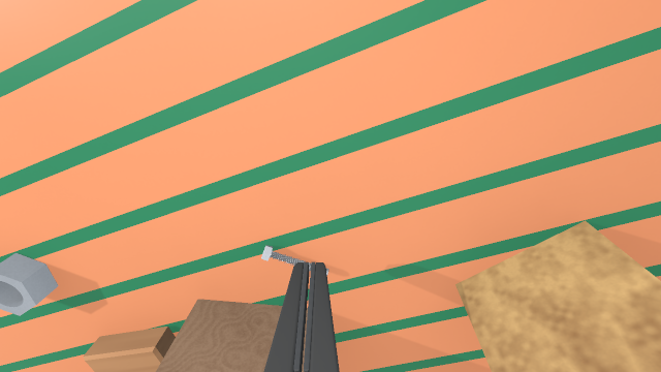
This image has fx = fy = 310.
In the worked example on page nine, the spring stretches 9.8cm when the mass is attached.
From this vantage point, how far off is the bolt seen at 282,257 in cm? 10.9 cm
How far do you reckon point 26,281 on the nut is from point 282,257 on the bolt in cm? 9.4 cm
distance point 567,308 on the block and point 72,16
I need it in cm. 15.2 cm
